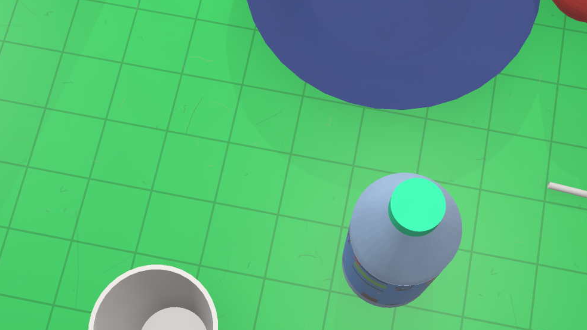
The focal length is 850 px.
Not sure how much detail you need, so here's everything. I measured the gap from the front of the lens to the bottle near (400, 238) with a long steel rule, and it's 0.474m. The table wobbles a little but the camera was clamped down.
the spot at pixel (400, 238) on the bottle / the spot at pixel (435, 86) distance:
0.2m
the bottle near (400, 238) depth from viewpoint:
0.474m
